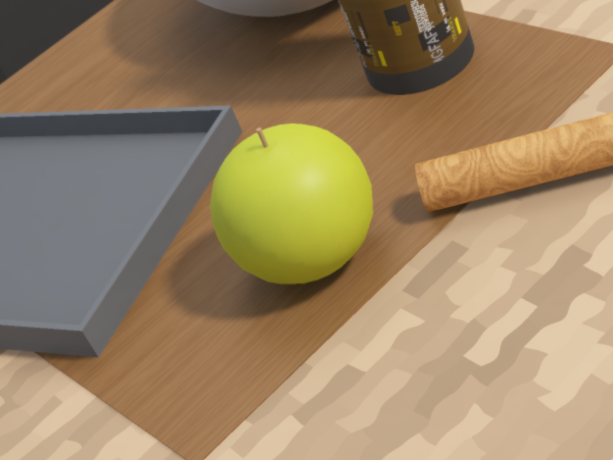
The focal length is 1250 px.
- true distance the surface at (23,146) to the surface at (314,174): 12 inches.
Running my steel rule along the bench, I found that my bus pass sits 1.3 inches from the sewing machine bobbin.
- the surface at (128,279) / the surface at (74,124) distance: 7 inches.
